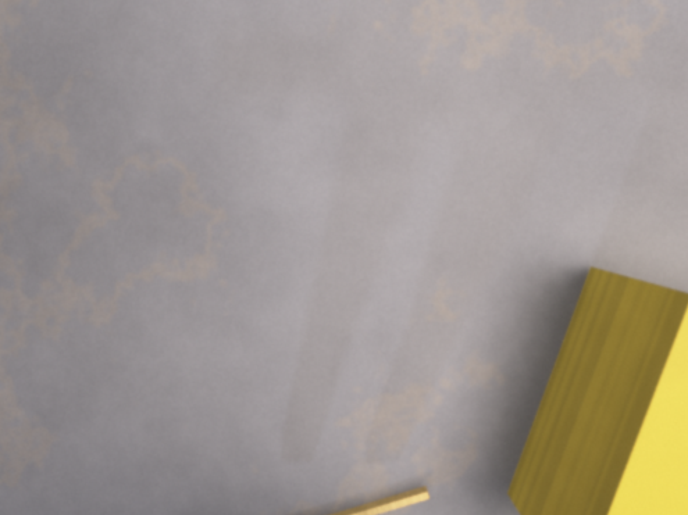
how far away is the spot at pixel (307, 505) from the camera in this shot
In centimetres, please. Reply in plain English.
Around 15.4 cm.
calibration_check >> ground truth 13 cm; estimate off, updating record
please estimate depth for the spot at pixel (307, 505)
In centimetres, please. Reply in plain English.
13 cm.
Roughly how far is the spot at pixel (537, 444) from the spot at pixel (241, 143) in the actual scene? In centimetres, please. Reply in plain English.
I get 8.3 cm.
